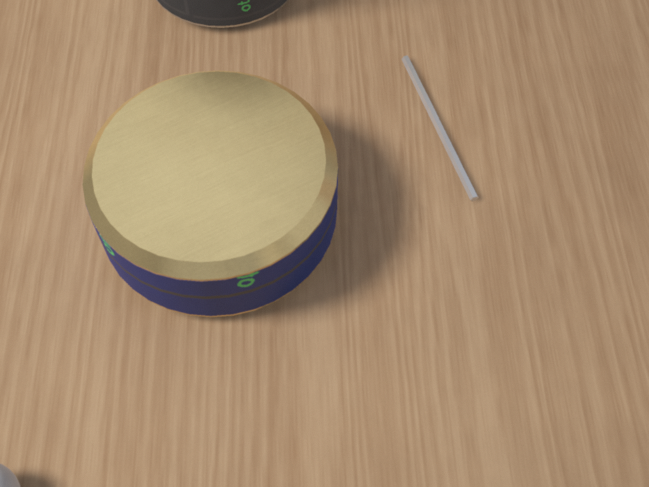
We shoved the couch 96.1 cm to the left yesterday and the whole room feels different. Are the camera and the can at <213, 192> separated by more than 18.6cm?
Yep.
